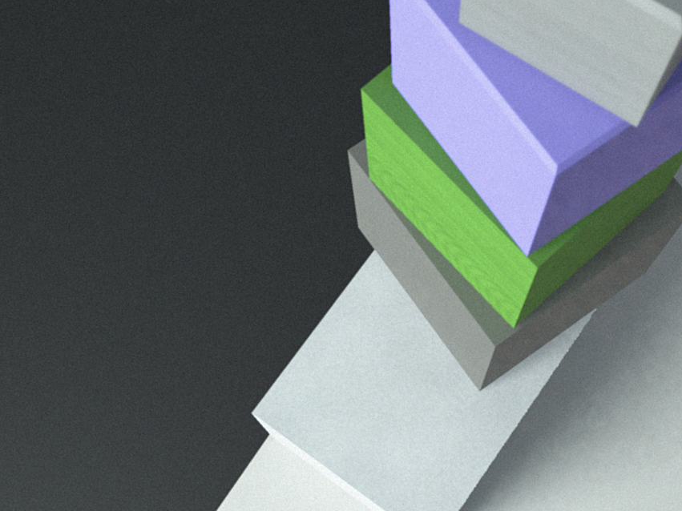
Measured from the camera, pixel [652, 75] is 12.6 cm away.
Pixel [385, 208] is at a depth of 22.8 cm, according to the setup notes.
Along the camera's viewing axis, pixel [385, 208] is 22.8 cm out.
